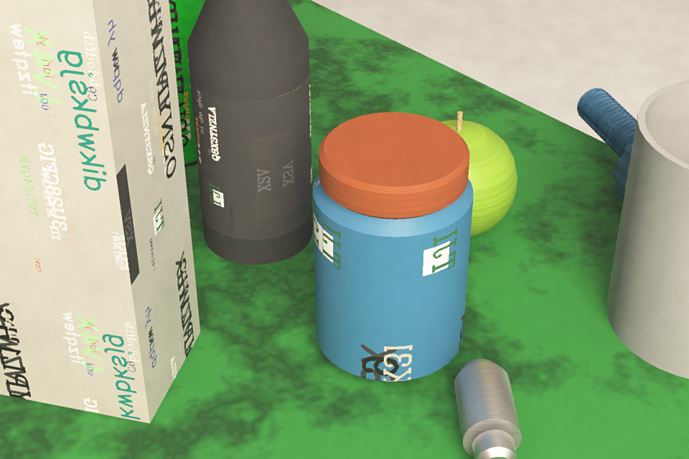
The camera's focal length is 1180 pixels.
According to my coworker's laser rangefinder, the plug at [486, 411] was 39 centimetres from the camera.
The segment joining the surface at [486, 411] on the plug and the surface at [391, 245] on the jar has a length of 6.3 centimetres.
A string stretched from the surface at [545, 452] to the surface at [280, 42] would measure 17.6 centimetres.
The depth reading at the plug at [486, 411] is 39 centimetres.
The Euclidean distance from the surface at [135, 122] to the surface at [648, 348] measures 20.6 centimetres.
